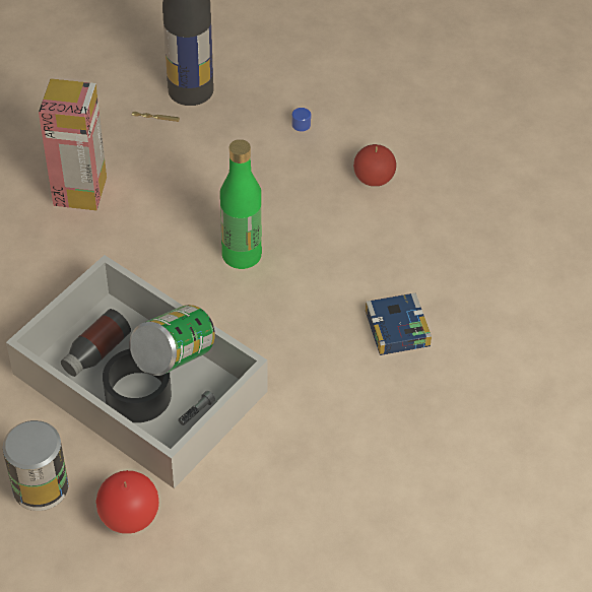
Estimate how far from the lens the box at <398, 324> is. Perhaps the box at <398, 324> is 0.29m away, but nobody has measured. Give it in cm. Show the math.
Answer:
Actual span ≈ 7.9 cm
Edge pixels: (370, 328), (424, 319)
Apparent span = √((424 - 370)² + (328 - 319)²) = 55 px
Focal length ≈ 1520 px
Distance = focal length × actual span / apparent span = 1520 × 7.9 / 55 = 218.3 cm
